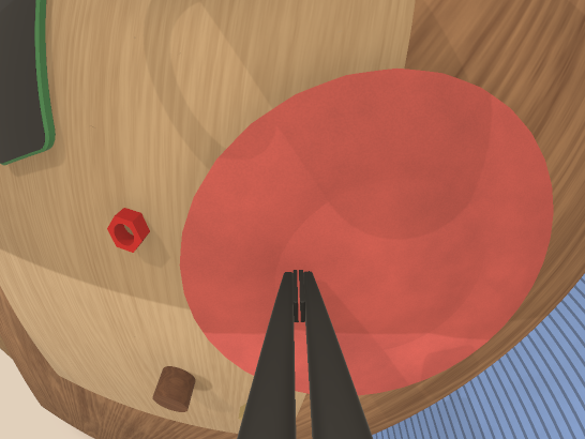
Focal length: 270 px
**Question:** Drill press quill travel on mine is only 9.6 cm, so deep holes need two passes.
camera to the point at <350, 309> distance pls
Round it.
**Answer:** About 15 cm.

